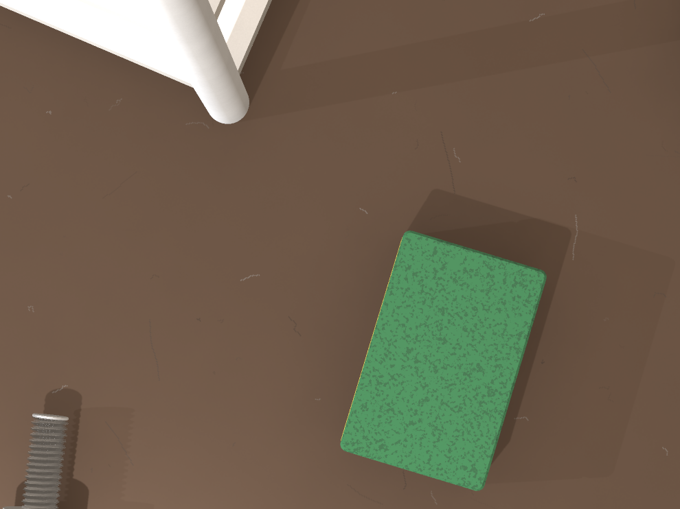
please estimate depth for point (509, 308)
0.78 metres
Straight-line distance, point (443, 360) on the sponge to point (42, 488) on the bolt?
0.18 metres
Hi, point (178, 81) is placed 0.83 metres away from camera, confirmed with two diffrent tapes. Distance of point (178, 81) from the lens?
0.83 metres
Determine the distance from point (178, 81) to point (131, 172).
0.04 metres
